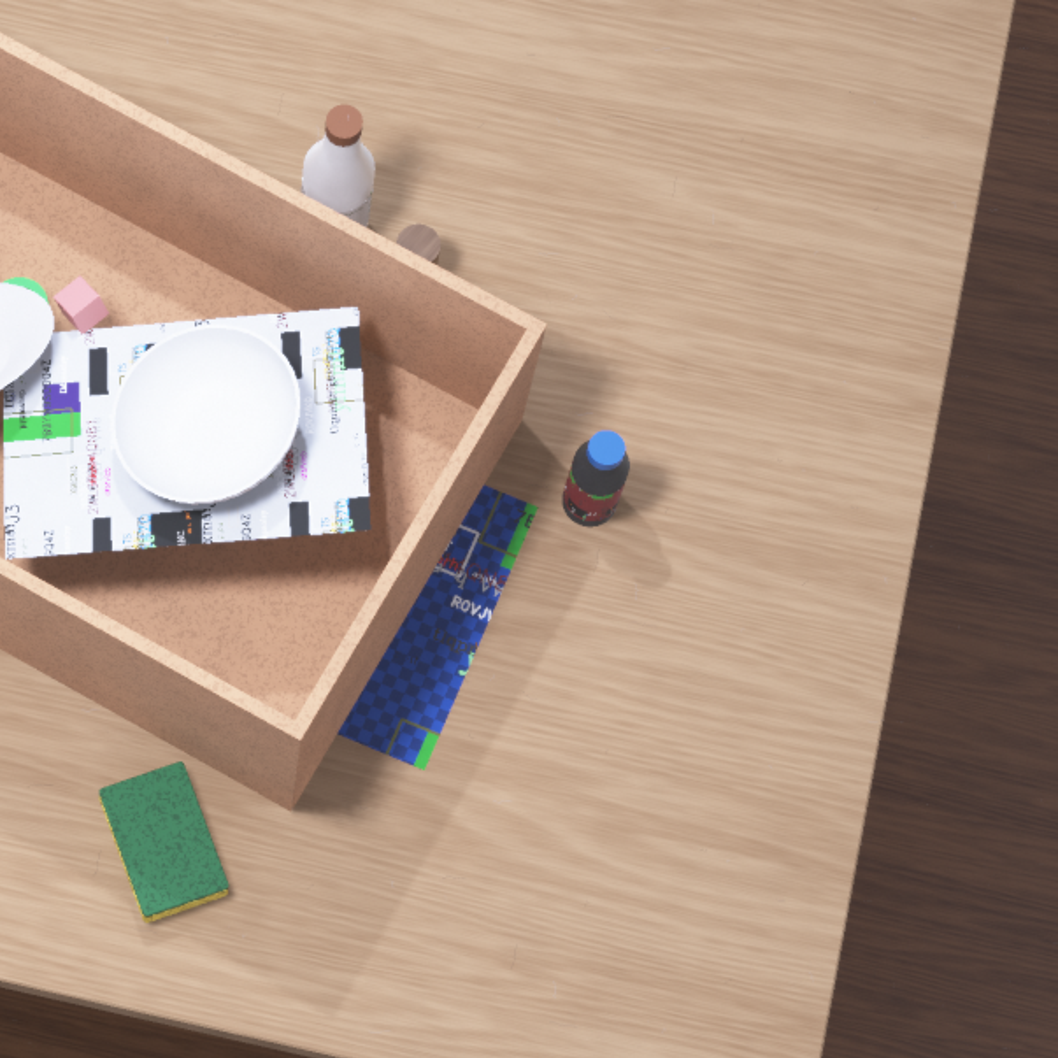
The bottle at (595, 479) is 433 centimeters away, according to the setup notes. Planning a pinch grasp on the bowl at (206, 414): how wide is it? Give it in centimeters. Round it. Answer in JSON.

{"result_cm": 20}

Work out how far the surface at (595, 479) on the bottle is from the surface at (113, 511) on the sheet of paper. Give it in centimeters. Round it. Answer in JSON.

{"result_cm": 54}

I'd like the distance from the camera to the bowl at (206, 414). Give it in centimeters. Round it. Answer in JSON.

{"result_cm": 430}

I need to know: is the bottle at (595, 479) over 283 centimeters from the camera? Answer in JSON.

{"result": true}

